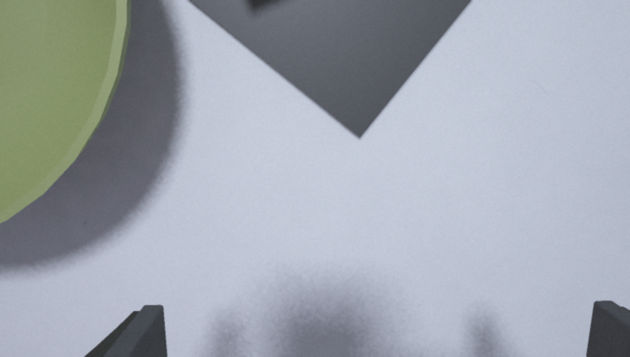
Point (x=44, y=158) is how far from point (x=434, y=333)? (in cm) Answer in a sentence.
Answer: That's roughly 19.1 centimeters.
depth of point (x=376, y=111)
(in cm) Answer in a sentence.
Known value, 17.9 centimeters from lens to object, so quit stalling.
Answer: That's given as 17.9 centimeters.
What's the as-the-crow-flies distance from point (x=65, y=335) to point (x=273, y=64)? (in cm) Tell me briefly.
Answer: Straight line: 16.5 centimeters.
